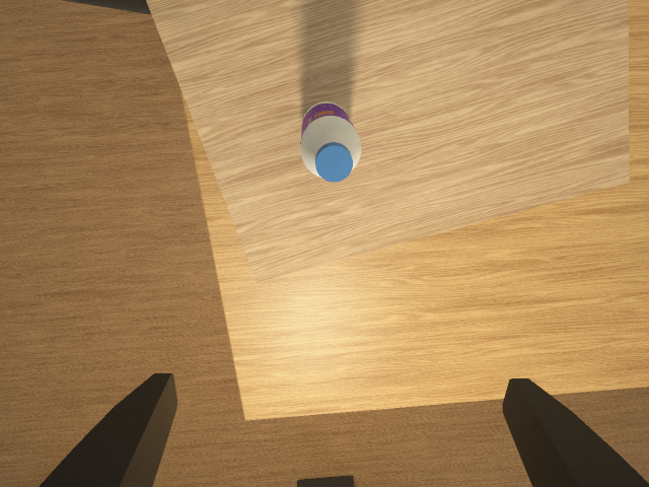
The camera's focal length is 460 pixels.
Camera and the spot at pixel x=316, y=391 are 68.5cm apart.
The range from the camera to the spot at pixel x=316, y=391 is 68.5cm.
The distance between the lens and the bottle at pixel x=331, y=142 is 37.1cm.
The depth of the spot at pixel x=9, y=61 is 117.4cm.
